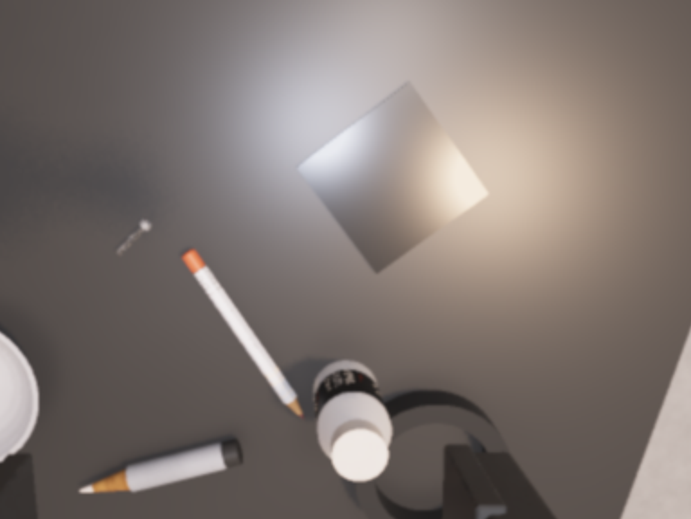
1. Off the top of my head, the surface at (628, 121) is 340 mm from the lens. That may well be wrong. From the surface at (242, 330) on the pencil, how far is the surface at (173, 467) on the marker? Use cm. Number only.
10.2
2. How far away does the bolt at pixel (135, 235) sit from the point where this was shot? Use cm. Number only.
42.8
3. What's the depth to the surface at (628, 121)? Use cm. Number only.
44.7
